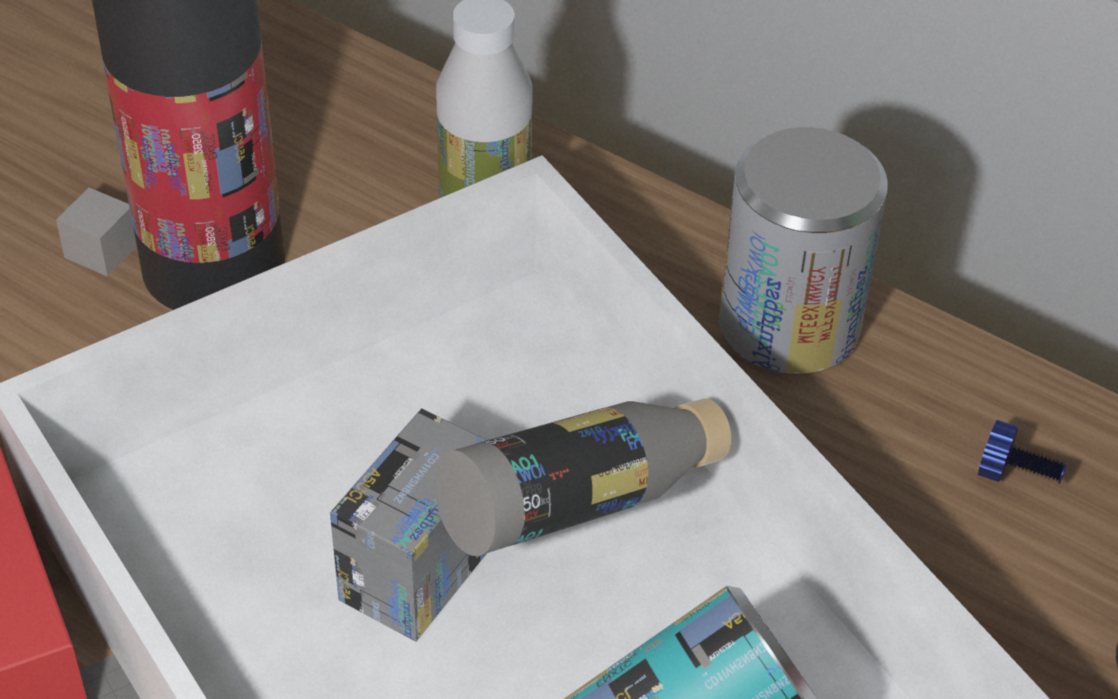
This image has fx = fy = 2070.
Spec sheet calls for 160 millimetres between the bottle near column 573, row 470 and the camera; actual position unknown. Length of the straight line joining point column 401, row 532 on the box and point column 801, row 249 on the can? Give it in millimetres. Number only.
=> 242
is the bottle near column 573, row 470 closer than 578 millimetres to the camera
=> No
